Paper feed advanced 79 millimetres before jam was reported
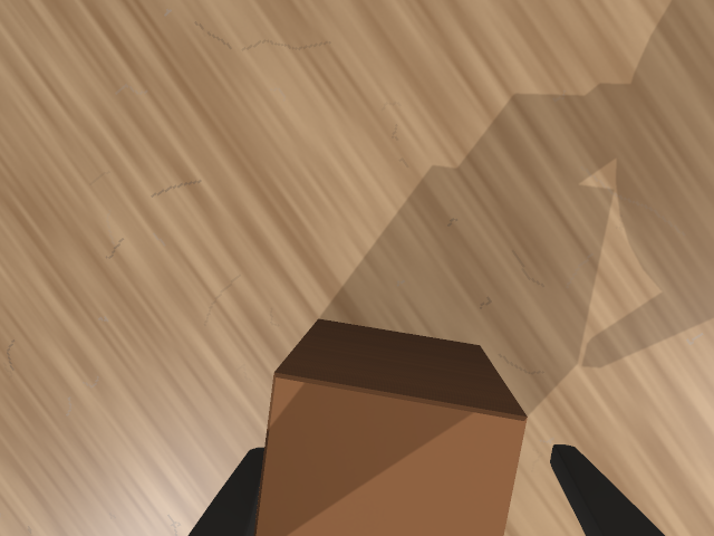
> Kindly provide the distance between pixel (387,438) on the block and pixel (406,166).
About 74 millimetres
